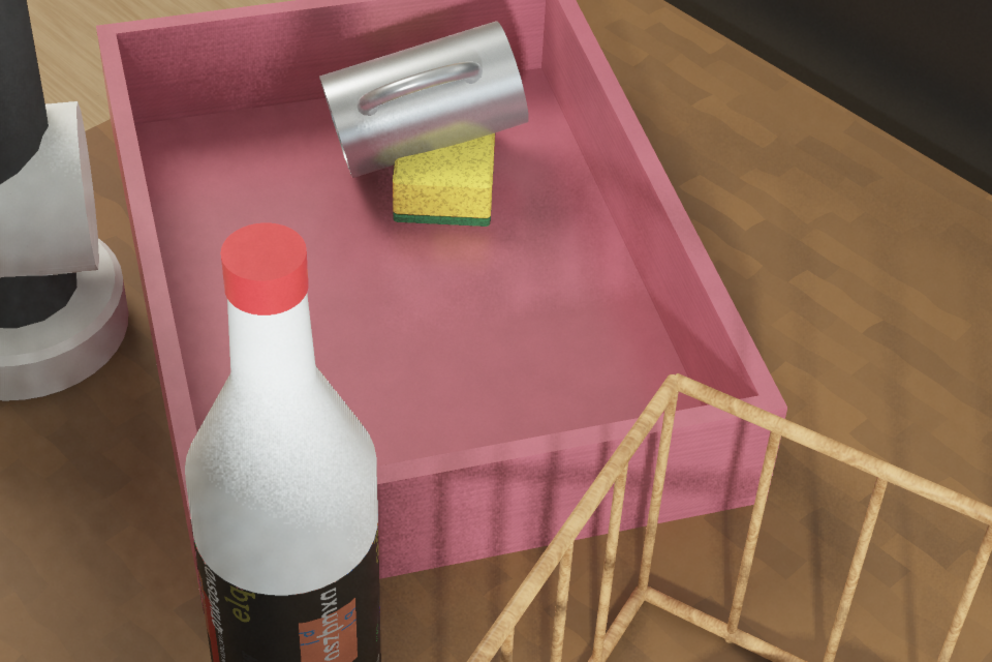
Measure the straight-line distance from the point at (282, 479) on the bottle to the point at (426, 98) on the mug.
~43.2 centimeters
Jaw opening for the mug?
~6.2 centimeters
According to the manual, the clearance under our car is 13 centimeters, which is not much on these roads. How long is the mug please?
~11.4 centimeters
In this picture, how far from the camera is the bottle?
~66.1 centimeters
